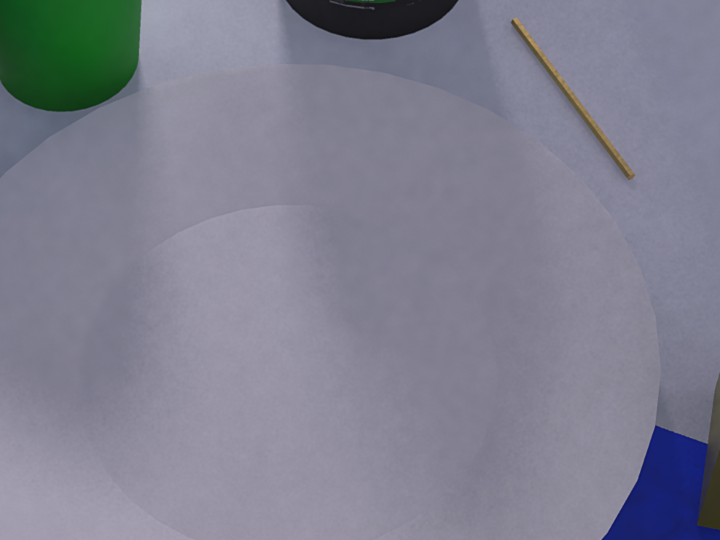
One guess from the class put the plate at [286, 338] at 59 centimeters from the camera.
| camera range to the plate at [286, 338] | 58.3 centimeters |
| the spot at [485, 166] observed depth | 61 centimeters |
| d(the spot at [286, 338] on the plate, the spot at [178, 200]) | 6.2 centimeters |
